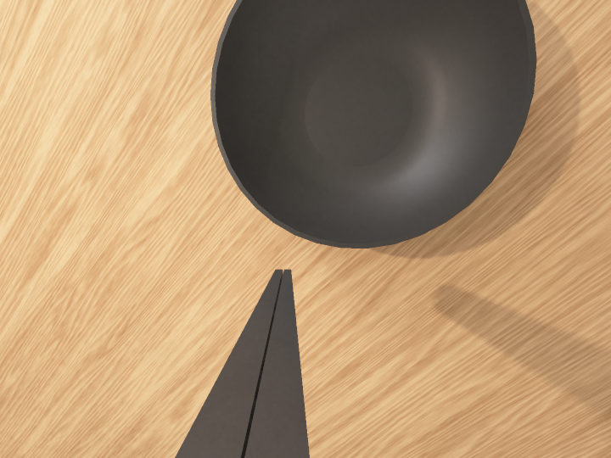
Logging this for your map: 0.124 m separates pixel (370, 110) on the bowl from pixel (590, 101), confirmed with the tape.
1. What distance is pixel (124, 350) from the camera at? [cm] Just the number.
27
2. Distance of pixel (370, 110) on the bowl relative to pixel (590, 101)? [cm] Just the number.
12.4
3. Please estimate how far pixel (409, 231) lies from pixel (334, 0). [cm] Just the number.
14.3
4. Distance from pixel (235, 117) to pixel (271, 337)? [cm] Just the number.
14.6
